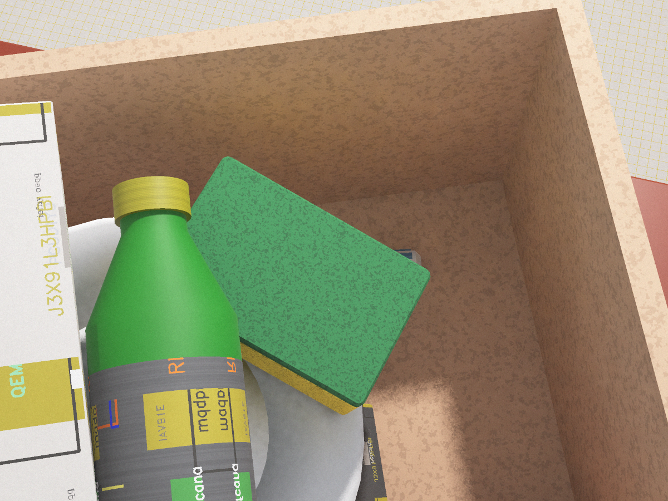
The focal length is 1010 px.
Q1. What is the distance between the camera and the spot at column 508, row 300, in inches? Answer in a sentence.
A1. The spot at column 508, row 300 sits 22 inches from the camera.

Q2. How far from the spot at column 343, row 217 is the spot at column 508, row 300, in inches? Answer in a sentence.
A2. The 3D distance between the spot at column 508, row 300 and the spot at column 343, row 217 comes to 4.1 inches.

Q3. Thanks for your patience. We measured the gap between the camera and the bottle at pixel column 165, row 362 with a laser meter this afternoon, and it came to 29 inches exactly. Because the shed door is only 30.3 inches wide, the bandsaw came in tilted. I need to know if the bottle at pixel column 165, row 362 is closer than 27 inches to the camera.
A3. No.

